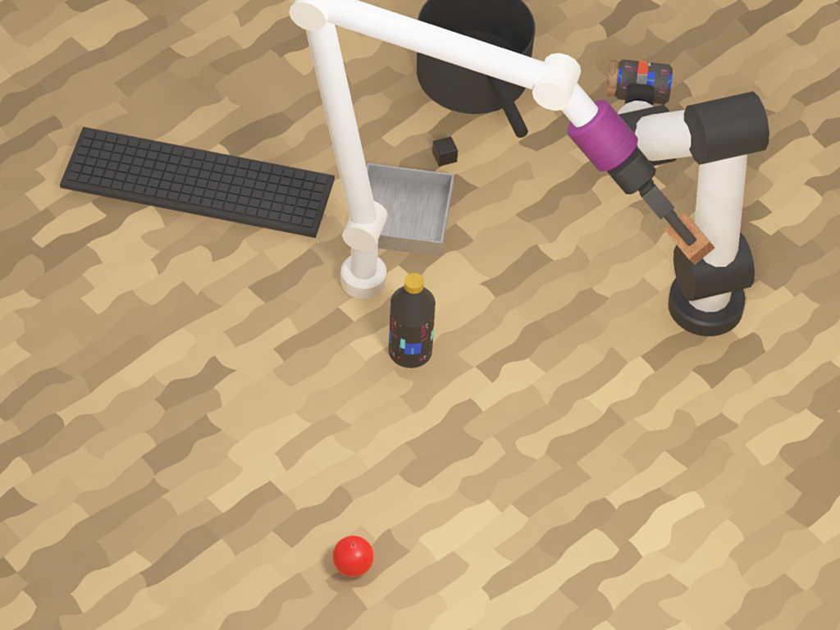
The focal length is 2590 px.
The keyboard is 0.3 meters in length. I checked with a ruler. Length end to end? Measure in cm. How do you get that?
Real size = 30.0 cm (from the question)
Answer: 30.0 cm
